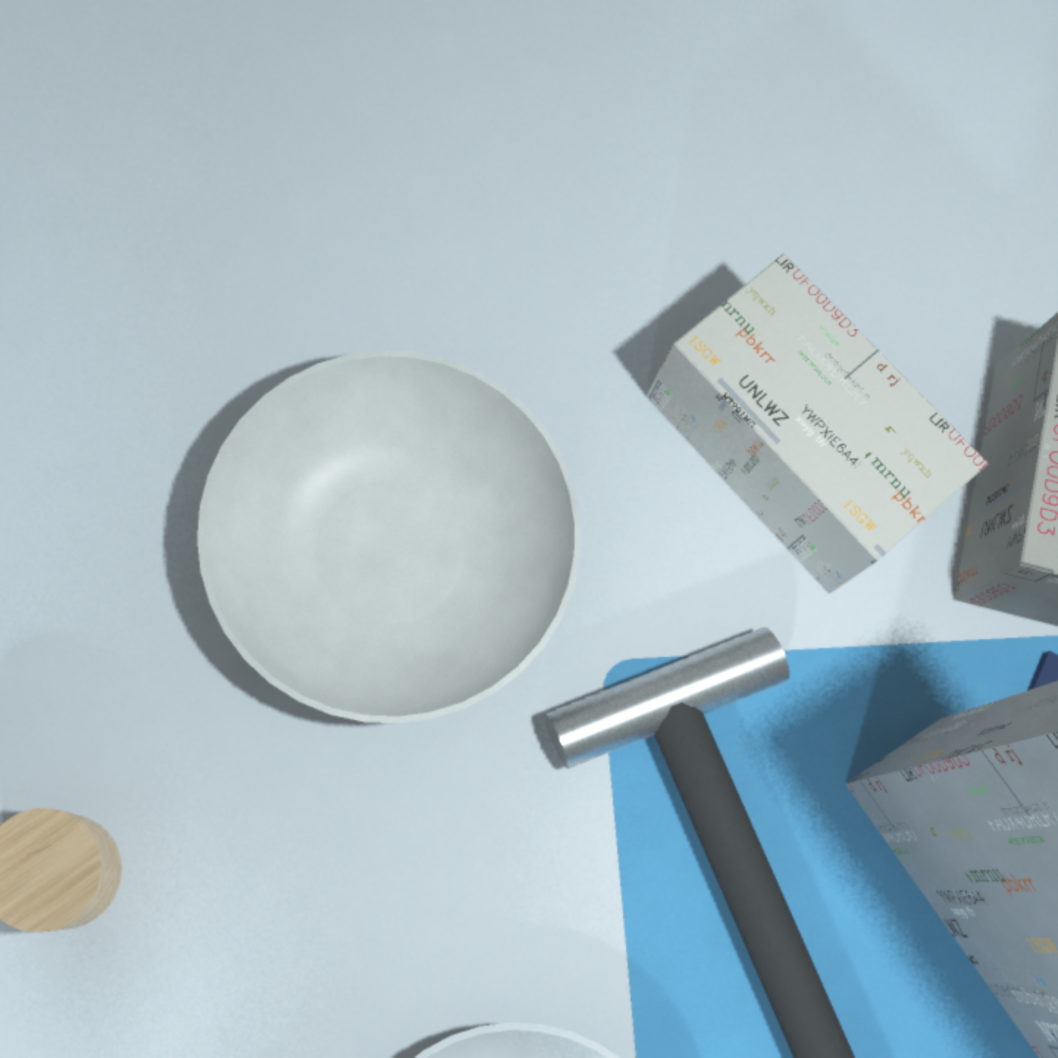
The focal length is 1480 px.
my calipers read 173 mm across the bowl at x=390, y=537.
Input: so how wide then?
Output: 173 mm
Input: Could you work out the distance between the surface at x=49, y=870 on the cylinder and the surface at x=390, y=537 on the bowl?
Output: 217 mm
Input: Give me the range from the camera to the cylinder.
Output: 625 mm
